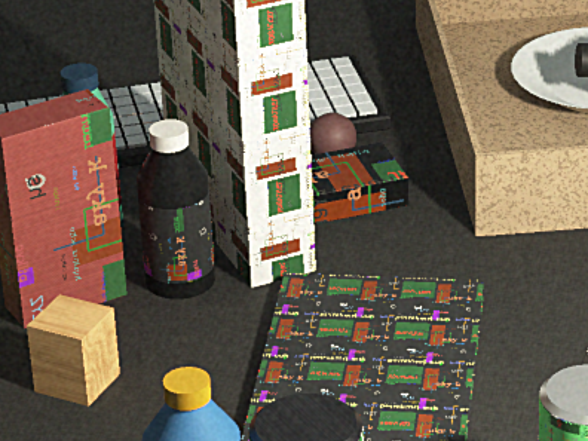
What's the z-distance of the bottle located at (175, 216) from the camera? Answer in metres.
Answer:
1.77 m
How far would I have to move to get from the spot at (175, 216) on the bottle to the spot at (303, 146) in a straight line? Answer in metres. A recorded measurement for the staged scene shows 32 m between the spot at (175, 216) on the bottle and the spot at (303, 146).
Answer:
32 m can't be right. It looks like about 0.11 m.
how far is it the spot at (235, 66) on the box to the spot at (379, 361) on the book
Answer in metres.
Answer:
0.25 m
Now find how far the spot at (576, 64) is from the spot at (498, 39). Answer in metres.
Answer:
0.18 m
